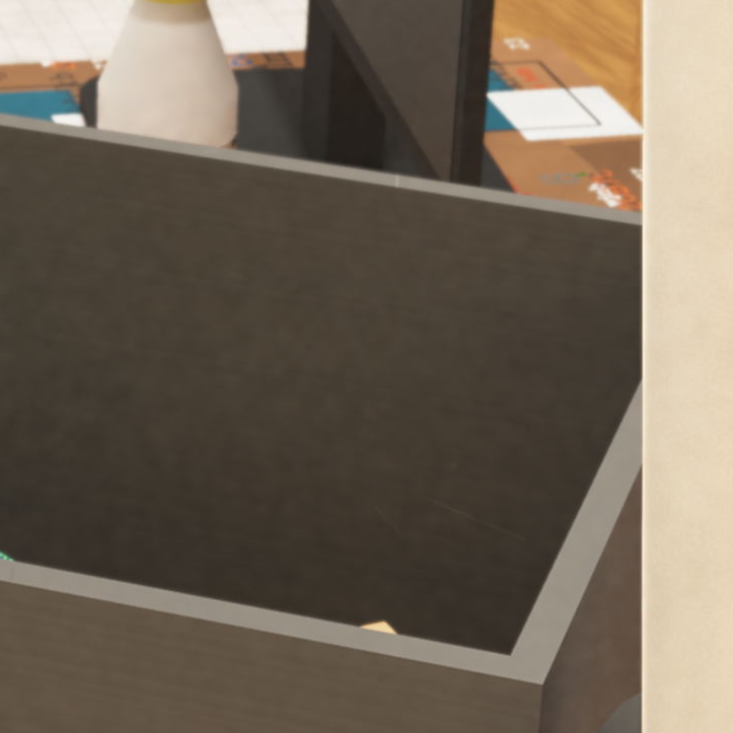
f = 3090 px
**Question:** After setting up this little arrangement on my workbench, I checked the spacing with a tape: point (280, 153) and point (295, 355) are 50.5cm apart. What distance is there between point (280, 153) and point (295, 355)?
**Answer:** 50.5cm

